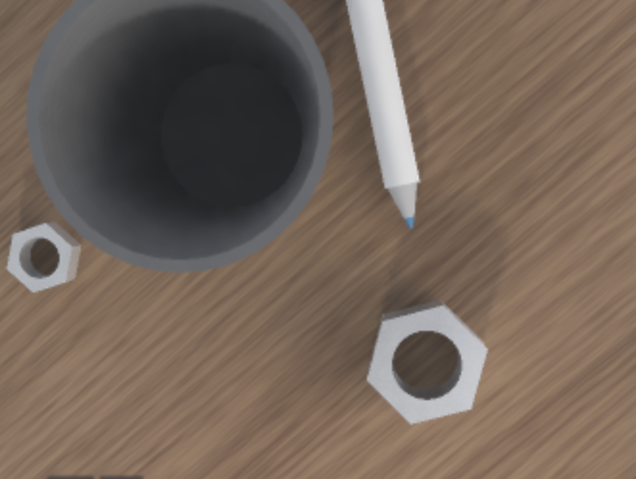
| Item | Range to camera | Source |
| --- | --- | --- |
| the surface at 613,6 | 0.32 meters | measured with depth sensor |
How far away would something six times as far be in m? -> 1.92 meters
